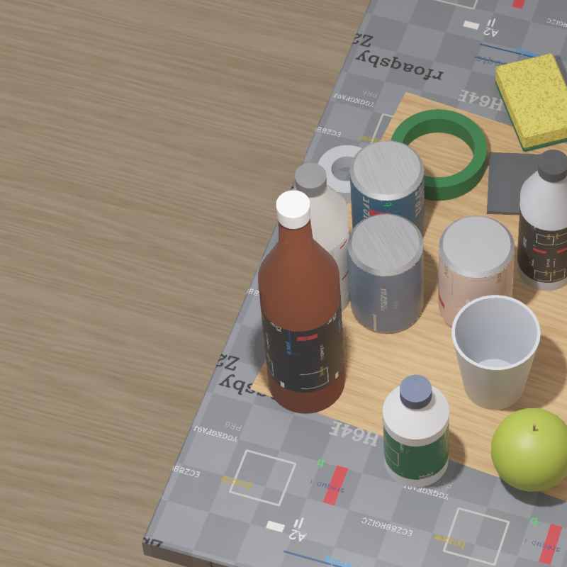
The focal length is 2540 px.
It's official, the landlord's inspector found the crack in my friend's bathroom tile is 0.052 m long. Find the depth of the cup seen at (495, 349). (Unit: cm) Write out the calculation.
Actual size ≈ 8.6 cm
Edge pixels: (457, 361), (539, 341)
Size in pixels = √((539 − 457)² + (361 − 341)²) = 84 px
Distance from the camera = focal length × actual size / size in pixels = 2540 × 8.6 / 84 = 260.0 cm
